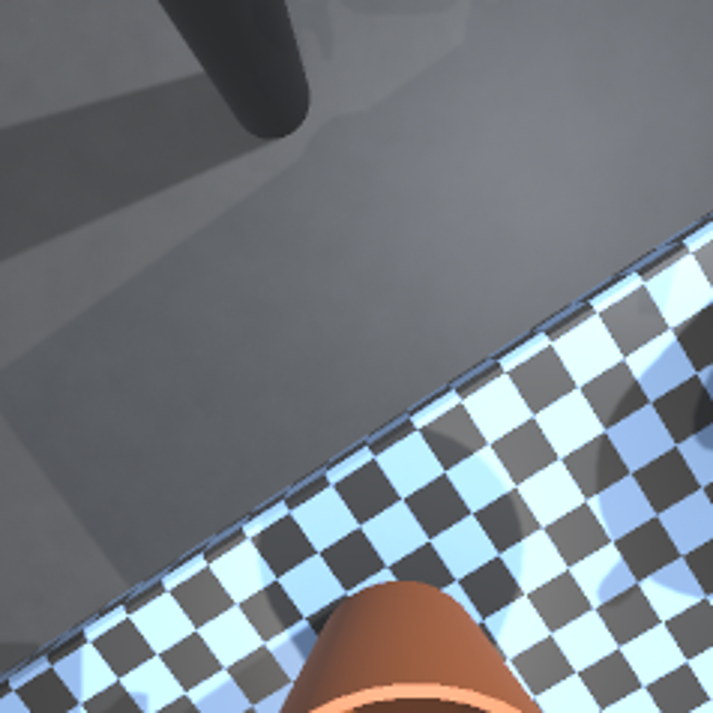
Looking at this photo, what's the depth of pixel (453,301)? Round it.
~35 inches
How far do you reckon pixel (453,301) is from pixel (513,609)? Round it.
~26 inches
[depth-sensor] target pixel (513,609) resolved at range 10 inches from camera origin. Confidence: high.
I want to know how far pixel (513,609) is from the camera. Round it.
10 inches
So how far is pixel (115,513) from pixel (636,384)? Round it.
~32 inches
